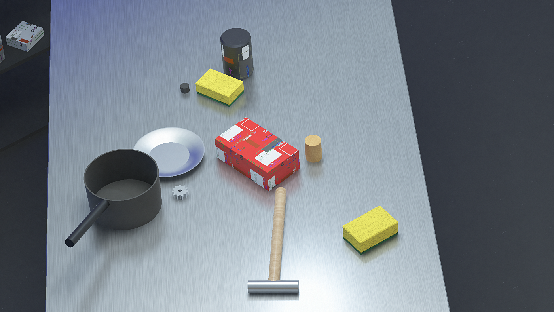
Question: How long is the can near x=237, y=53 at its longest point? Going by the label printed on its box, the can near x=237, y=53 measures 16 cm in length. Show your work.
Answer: Actual size ≈ 16.0 cm (as stated)
Answer: 16.0 cm
